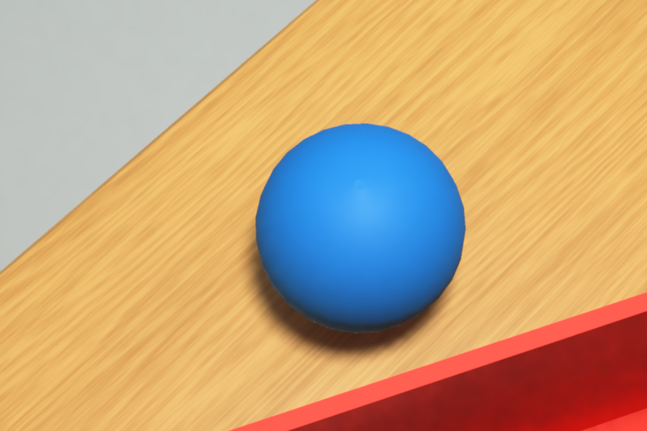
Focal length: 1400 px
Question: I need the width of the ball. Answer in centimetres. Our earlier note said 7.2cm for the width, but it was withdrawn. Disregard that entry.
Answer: 6.5cm

